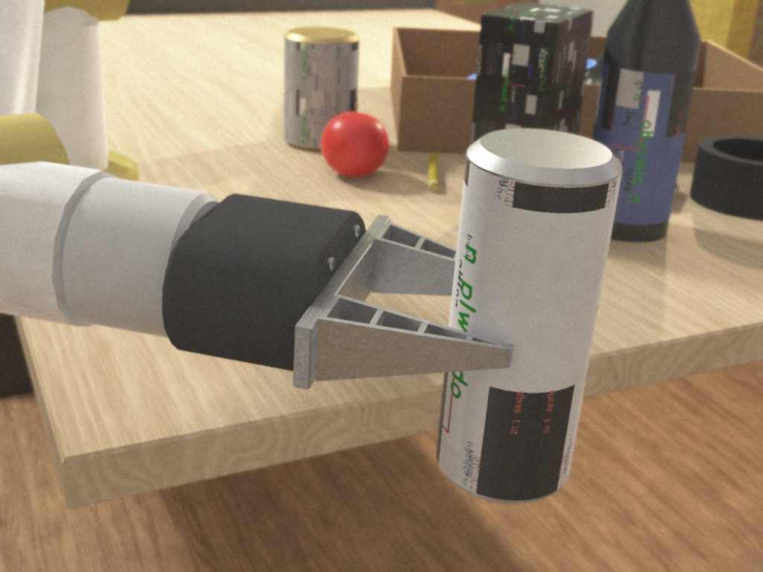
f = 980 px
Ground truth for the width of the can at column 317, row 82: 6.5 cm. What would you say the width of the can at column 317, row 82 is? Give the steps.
Actual size ≈ 6.5 cm (your figure)
There's nothing to calculate: the width is 6.5 cm.
